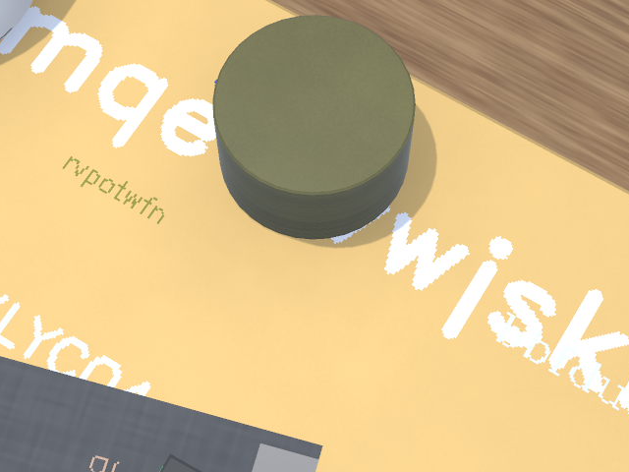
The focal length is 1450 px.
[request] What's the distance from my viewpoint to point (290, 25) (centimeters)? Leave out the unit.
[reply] 42.2
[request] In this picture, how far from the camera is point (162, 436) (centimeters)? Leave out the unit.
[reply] 40.8
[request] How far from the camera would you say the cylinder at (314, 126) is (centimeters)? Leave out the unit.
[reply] 40.9
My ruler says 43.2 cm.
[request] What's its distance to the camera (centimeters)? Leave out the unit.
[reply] 43.2
